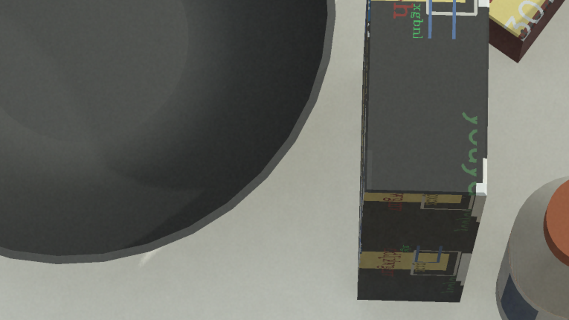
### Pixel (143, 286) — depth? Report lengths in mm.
1026 mm

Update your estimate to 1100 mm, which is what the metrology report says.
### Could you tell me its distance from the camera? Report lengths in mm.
1100 mm

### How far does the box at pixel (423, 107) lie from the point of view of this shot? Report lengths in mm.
922 mm

